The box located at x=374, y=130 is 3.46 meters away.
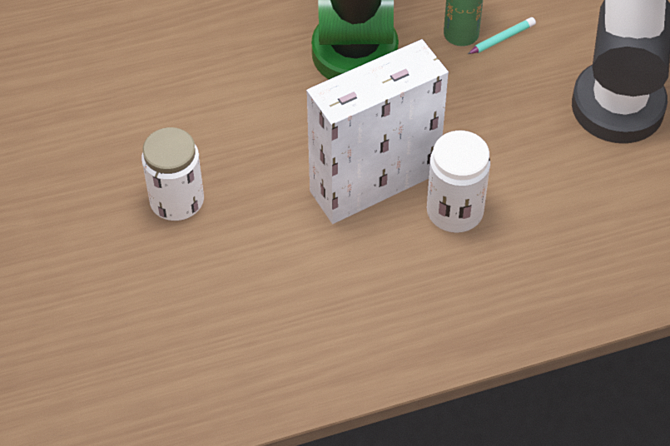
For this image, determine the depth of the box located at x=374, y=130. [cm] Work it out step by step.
Depth ~ 346.0 cm (given)
So the depth is 346.0 cm.
